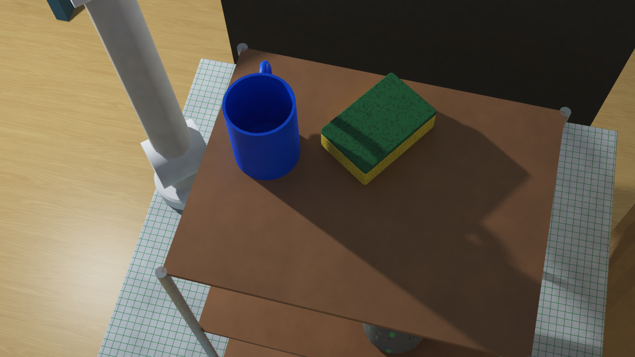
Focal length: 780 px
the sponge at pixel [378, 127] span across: 75 mm.
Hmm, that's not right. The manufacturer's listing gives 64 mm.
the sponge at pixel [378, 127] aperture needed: 64 mm.
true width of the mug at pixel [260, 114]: 60 mm.
